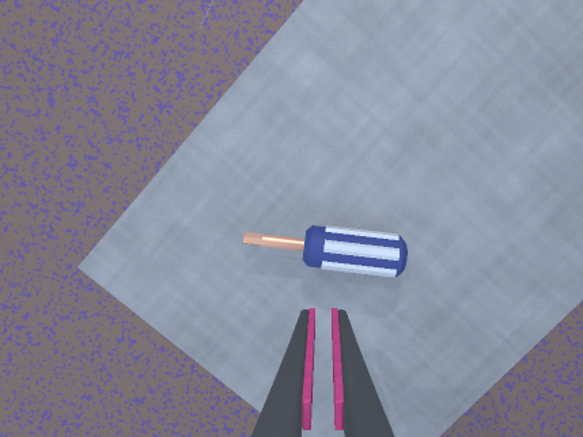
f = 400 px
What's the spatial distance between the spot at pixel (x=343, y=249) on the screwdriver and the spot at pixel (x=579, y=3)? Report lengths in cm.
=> Around 17.4cm
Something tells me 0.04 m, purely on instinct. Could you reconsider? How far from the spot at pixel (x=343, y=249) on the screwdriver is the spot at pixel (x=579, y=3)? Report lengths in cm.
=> Around 17.4cm
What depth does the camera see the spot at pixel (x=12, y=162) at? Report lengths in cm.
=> Around 22.6cm
